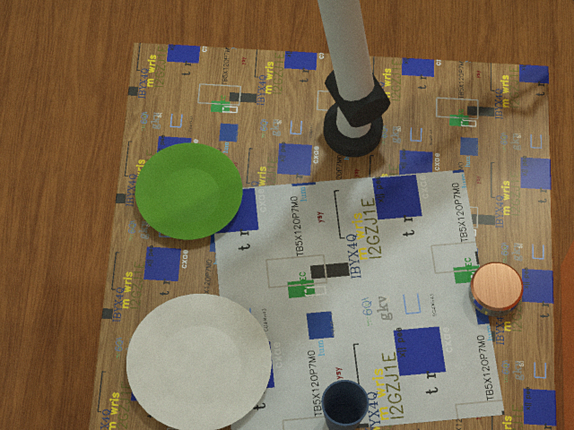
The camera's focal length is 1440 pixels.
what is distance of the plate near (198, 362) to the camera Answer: about 2.28 metres
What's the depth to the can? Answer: about 2.31 metres
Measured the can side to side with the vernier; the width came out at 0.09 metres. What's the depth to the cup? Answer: about 2.42 metres
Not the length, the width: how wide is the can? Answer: 0.09 metres
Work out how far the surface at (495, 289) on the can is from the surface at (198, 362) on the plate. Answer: about 0.52 metres
